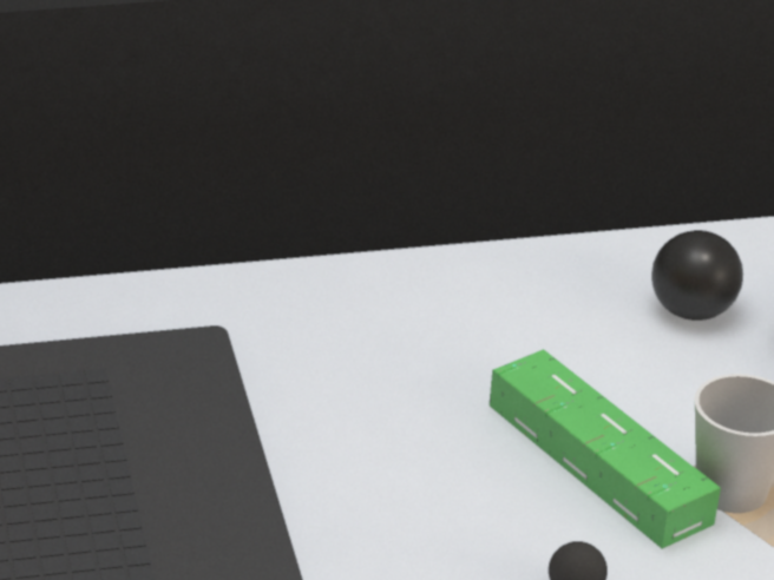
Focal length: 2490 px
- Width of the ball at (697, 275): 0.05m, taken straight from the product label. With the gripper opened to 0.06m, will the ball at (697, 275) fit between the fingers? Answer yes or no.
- yes
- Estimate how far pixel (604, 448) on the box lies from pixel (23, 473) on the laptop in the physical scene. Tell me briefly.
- Straight line: 0.3m.
